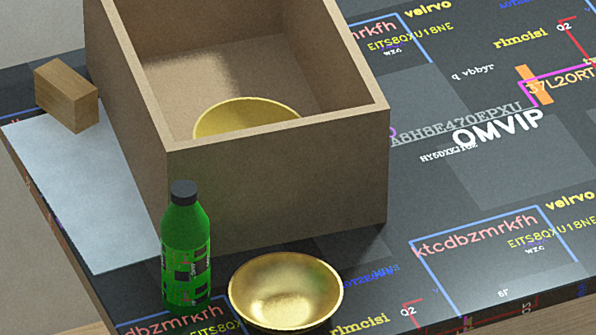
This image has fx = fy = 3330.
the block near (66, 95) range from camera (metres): 3.92
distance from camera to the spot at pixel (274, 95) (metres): 4
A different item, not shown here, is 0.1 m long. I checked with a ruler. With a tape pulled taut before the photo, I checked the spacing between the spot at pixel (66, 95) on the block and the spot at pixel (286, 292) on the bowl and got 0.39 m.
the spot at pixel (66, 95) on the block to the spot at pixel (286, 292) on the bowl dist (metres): 0.39
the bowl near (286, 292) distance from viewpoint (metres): 3.73
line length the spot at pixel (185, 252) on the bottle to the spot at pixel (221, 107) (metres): 0.28
